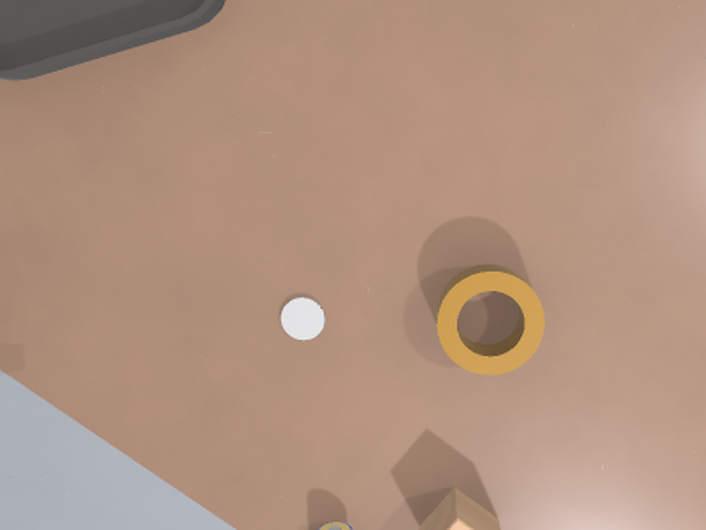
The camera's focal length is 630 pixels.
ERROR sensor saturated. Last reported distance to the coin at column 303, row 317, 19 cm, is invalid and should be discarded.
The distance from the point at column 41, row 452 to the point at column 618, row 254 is 31.6 cm.
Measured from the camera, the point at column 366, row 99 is 29.9 cm away.
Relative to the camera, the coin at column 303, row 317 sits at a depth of 31.9 cm.
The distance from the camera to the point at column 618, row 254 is 29.8 cm.
